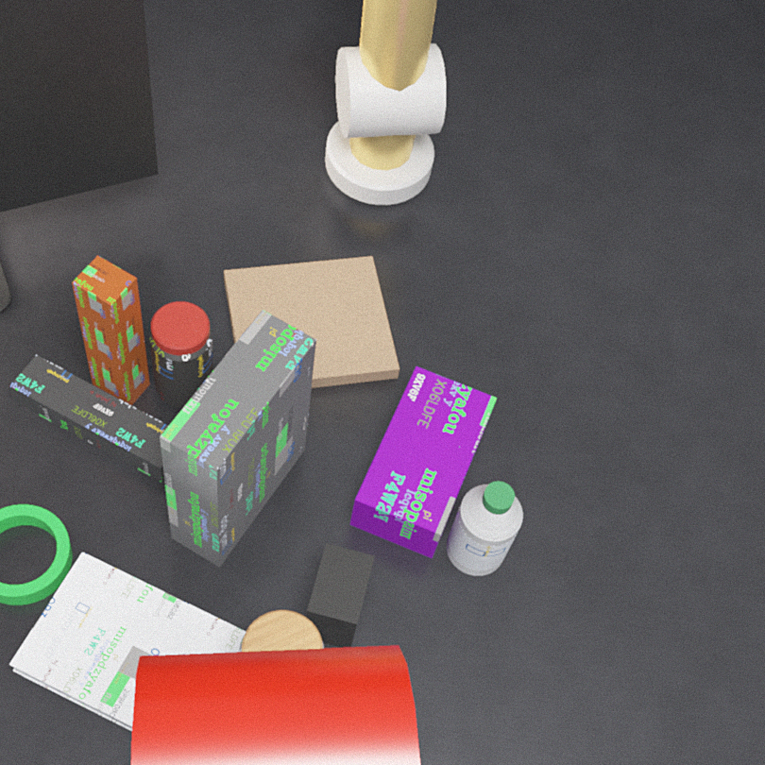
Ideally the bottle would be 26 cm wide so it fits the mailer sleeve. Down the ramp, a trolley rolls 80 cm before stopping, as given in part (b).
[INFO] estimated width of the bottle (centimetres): 6
